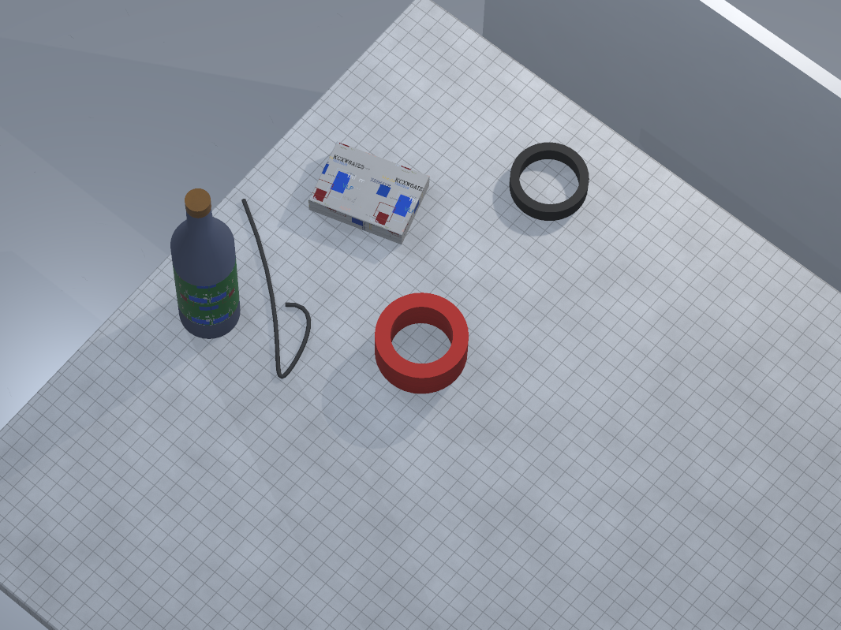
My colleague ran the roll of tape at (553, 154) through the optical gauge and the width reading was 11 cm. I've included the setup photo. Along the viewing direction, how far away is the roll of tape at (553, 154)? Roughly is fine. around 435 cm
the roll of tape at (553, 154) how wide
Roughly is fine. 11 cm
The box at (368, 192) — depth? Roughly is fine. around 431 cm
